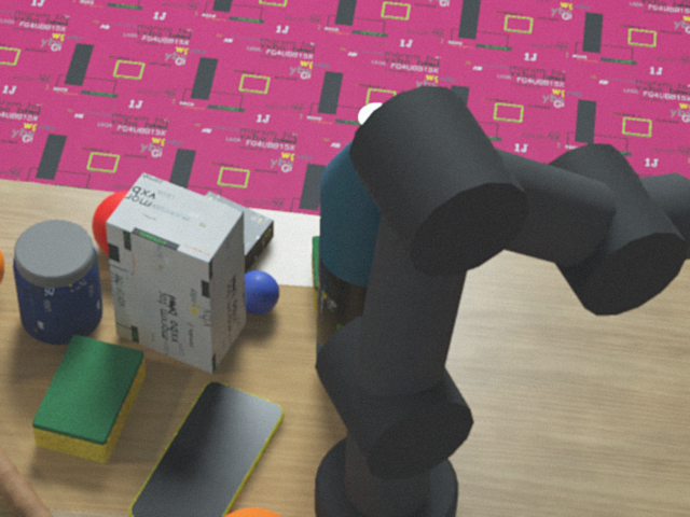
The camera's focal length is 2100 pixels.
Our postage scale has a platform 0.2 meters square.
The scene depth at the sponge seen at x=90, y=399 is 1.8 meters.
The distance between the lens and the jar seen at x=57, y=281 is 1.81 meters.
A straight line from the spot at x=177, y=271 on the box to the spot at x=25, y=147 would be 1.36 meters long.
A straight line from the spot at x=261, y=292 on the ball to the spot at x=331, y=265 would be 0.16 meters long.
